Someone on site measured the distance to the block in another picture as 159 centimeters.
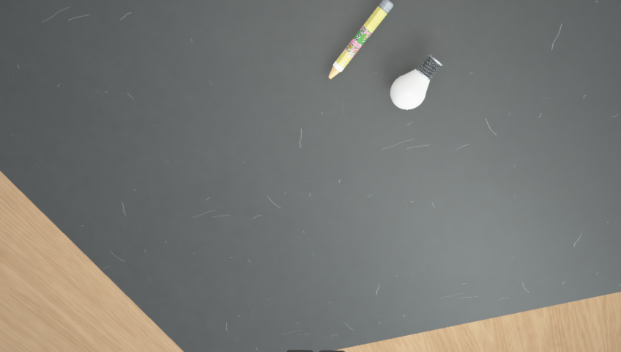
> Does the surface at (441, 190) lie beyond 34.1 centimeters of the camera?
Yes
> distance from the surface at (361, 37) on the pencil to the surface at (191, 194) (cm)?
27.2 centimeters
